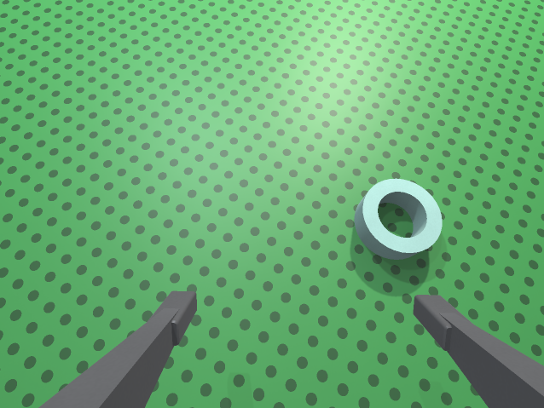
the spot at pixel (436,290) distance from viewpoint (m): 0.2
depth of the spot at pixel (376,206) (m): 0.2
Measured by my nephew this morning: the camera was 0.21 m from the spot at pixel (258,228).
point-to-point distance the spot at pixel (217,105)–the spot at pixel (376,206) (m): 0.15
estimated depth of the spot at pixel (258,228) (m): 0.21
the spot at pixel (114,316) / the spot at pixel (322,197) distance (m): 0.16
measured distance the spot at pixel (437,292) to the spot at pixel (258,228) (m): 0.13
